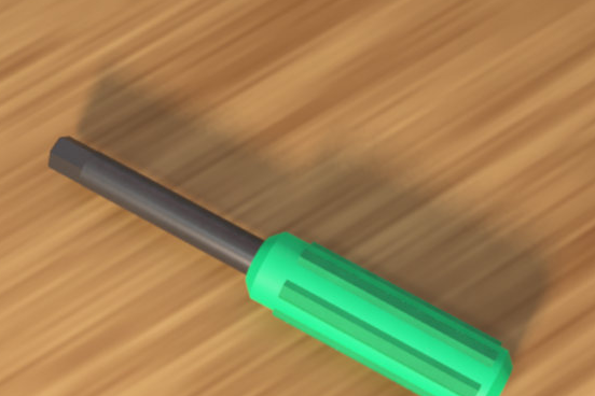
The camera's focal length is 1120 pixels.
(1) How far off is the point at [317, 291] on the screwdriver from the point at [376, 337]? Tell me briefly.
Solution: 1.8 cm or so.
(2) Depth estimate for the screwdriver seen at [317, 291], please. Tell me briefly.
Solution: Approximately 26.9 cm.
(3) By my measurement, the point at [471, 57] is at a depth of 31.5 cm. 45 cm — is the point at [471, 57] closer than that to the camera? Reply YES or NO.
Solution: YES
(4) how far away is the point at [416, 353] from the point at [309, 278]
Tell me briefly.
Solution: Straight line: 3.1 cm.
